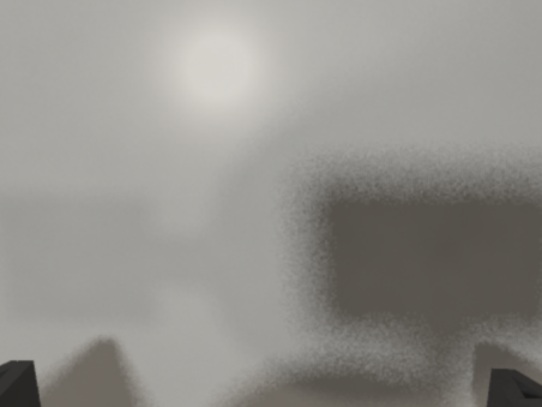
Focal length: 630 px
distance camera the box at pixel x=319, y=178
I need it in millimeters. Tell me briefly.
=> Roughly 148 mm.
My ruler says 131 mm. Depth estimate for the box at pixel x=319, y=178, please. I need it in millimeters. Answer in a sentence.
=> It's 131 mm away.
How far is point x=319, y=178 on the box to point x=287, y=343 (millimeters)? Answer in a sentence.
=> It comes to 41 mm.
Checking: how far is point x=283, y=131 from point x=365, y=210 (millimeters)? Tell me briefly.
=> Straight line: 24 mm.
